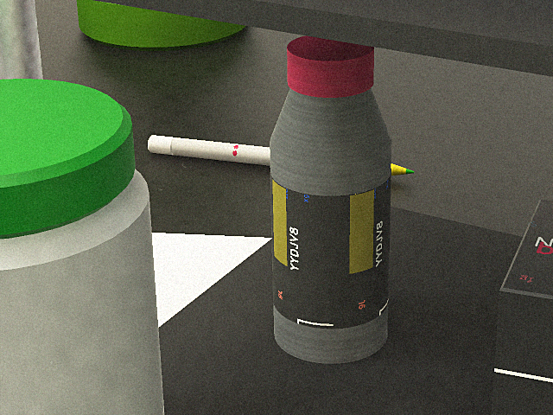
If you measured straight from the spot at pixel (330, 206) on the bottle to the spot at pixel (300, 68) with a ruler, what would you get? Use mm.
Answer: Around 49 millimeters, point to point.
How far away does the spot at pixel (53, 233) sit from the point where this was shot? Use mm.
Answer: I'd say 276 millimeters.
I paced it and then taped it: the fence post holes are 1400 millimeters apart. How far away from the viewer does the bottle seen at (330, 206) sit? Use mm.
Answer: It's roughly 437 millimeters from the lens.
